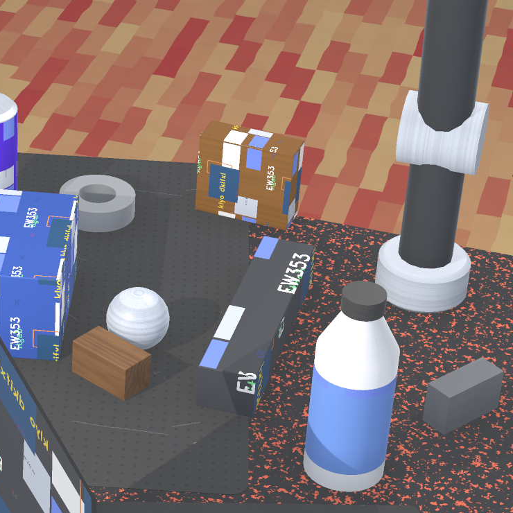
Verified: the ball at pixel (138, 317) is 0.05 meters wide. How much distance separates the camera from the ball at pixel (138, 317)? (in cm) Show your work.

Actual size ≈ 5.0 cm (as stated)
Edge pixels: (112, 301), (167, 330)
Size in the image = √((167 - 112)² + (330 - 301)²) = 62 px
Focal length ≈ 1910 px
Distance = focal length × actual size / size in the image = 1910 × 5.0 / 62 = 154.0 cm
